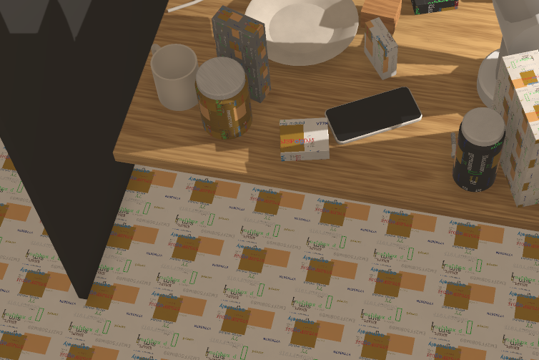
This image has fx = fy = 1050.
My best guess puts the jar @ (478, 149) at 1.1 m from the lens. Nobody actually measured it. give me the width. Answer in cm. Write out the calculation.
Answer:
Depth ≈ 166.6 cm
Edge pixels: (457, 145), (500, 153)
Span in pixels = √((500 − 457)² + (153 − 145)²) = 44 px
Physical span = depth × span in pixels ÷ focal length = 166.6 × 44 ÷ 1050 = 7.0 cm
